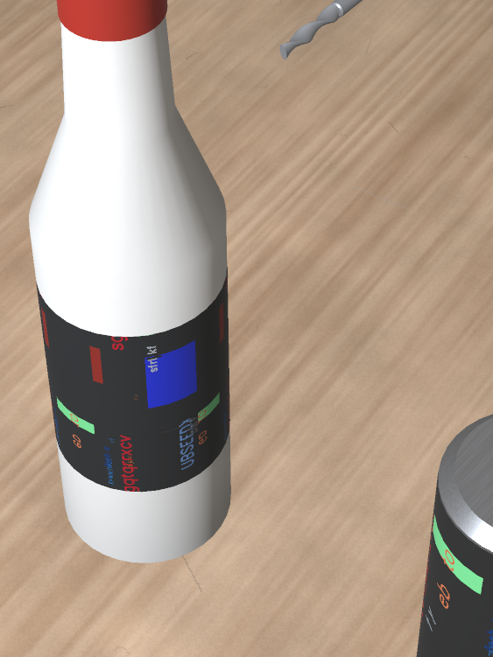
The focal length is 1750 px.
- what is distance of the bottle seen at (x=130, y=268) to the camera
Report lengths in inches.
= 20
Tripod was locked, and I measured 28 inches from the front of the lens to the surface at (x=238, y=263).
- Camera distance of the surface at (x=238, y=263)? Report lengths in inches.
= 28
